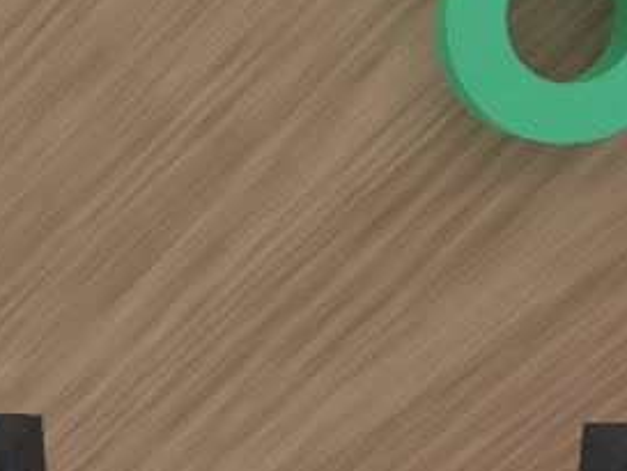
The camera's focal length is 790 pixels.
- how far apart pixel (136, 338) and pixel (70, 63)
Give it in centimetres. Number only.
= 7.8
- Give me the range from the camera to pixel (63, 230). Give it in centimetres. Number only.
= 22.1
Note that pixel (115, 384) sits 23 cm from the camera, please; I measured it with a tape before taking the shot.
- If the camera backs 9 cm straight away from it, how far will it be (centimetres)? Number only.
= 32
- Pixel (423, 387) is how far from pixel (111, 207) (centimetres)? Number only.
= 10.3
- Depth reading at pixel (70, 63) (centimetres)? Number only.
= 21.5
